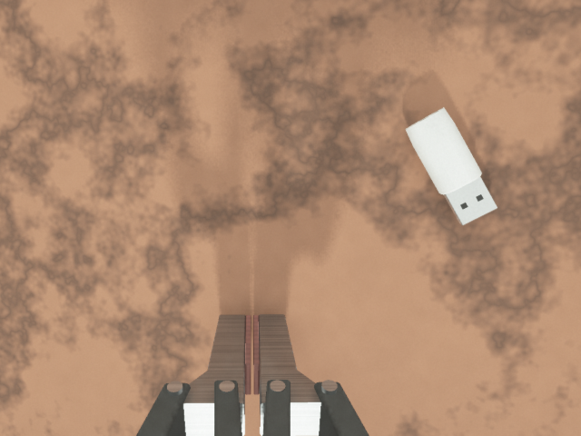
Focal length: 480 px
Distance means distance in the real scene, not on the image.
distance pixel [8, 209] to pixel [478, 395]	0.193 m
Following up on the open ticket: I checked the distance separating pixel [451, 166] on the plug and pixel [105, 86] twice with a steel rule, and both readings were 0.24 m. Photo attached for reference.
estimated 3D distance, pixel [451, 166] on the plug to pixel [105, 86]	0.24 m
